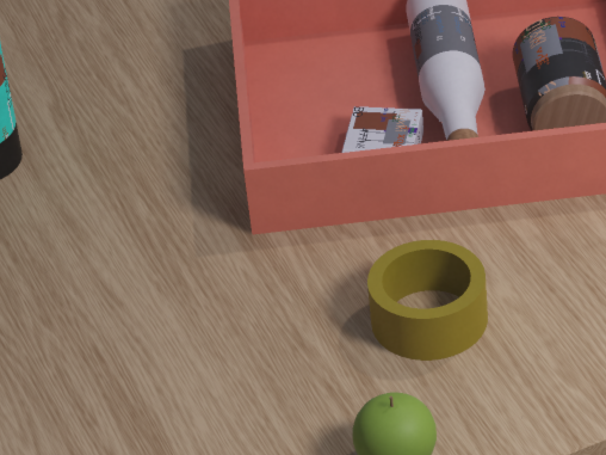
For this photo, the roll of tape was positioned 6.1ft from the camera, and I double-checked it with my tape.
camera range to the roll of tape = 6.1ft
